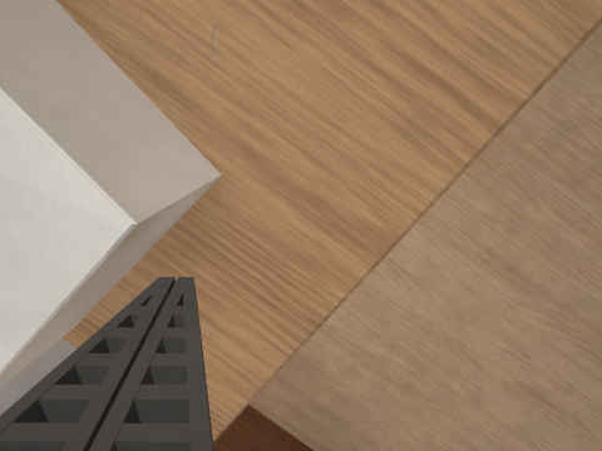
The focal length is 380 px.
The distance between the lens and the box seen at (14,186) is 9.4 centimeters.
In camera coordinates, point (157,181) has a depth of 10.9 centimeters.
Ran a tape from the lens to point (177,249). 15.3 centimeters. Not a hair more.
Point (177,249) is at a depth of 15.3 centimeters.
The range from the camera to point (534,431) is 98.9 centimeters.
